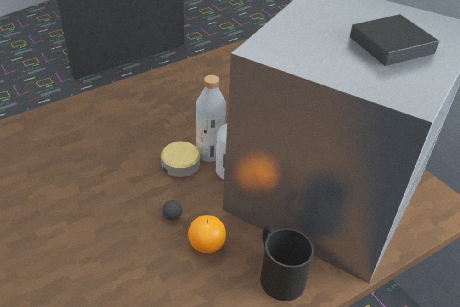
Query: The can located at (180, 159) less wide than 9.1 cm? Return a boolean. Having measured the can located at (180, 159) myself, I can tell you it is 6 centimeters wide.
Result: true
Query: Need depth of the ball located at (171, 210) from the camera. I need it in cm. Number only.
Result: 72.3
